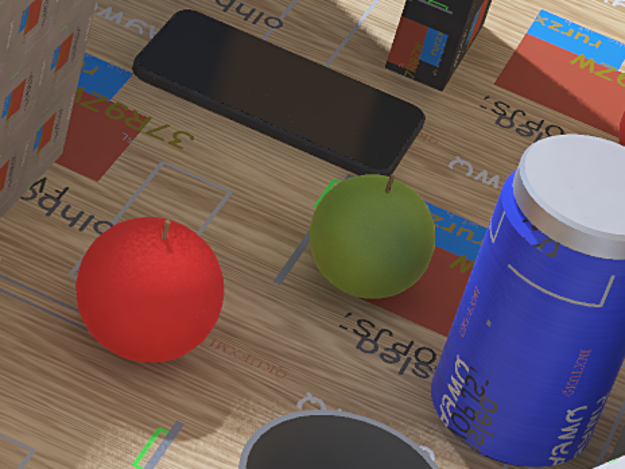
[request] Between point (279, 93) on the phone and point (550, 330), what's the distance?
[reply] roughly 300 mm
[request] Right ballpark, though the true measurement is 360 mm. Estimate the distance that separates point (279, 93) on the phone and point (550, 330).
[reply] I'll go with the given 360 mm.
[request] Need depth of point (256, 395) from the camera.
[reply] 1428 mm from the camera.
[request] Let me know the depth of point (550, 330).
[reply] That's 1362 mm.
